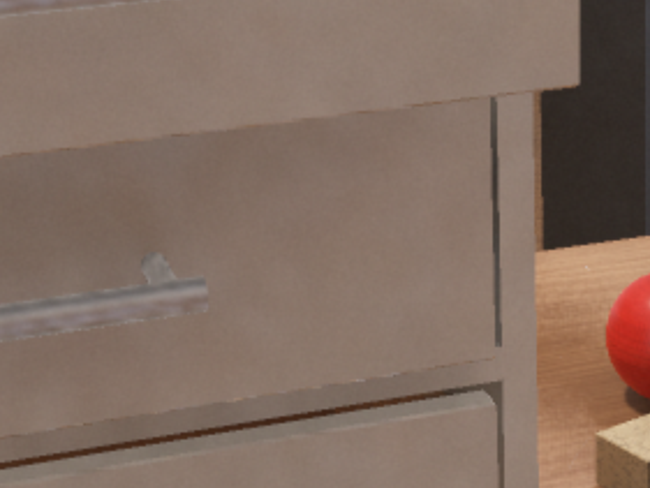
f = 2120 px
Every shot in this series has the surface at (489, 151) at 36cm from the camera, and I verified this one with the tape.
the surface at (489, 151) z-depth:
36cm
